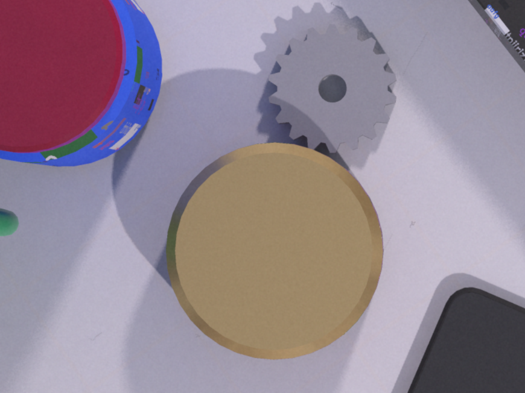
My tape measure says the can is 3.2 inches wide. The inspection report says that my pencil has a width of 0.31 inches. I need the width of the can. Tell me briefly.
The width of the can is 3.2 inches.
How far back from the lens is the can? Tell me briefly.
In camera coordinates, the can has a depth of 35 inches.
